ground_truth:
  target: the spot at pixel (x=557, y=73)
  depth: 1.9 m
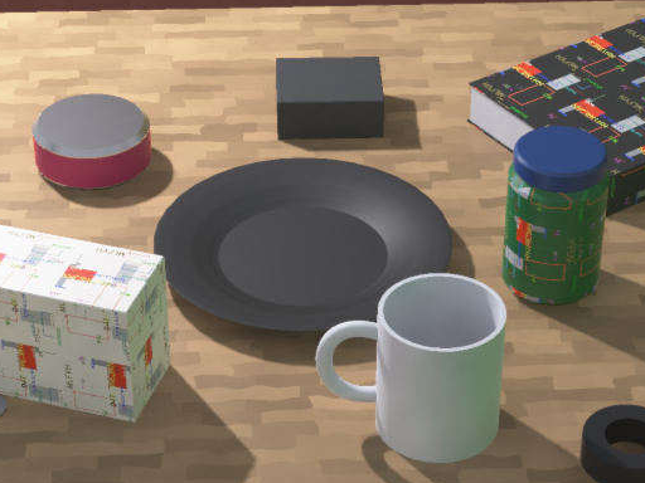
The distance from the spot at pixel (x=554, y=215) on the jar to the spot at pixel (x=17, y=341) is 0.451 m.
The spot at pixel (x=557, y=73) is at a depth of 1.9 m.
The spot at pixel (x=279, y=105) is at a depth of 1.858 m.
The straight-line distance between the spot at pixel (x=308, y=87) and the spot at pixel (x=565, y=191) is 0.375 m.
